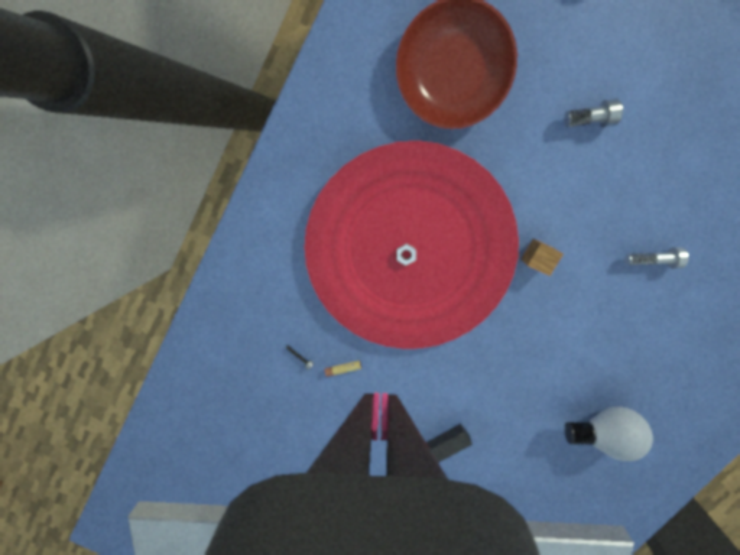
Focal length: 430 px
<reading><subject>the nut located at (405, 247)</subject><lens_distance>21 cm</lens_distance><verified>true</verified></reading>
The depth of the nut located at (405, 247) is 21 cm.
